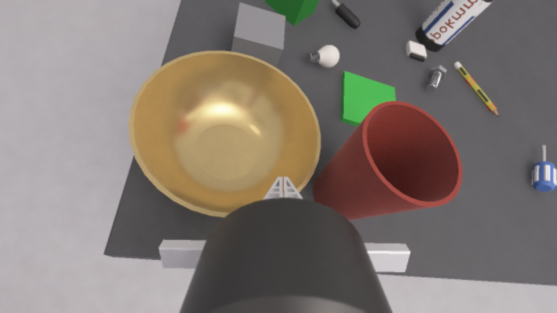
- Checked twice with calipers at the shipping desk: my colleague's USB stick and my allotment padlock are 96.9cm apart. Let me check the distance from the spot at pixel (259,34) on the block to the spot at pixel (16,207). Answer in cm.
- About 95.4 cm.
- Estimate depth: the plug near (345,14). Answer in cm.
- 37.2 cm from the camera.
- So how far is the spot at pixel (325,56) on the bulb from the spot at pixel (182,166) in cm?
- I get 20.3 cm.
